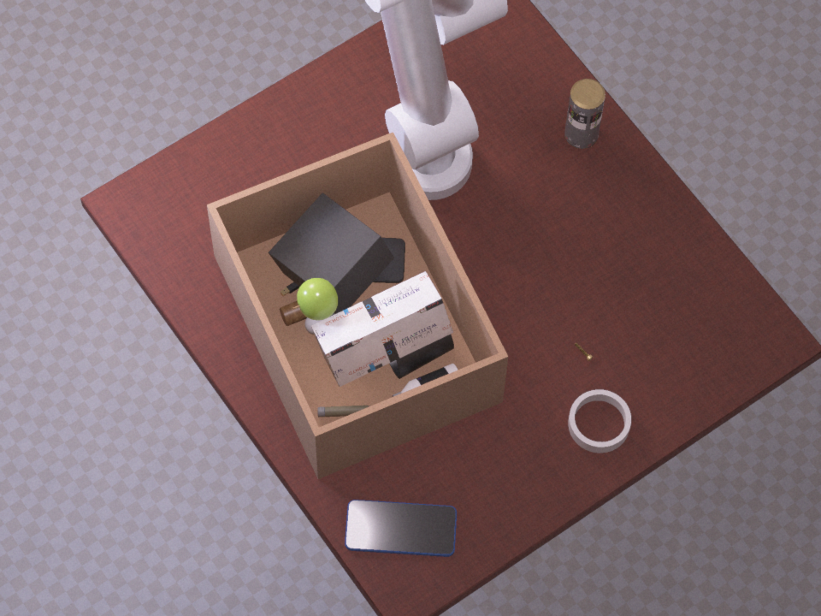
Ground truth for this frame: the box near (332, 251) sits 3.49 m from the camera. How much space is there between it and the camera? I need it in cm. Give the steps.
Distance from the camera: about 349.0 cm, as given
No estimate is needed, so the answer is 349.0 cm.
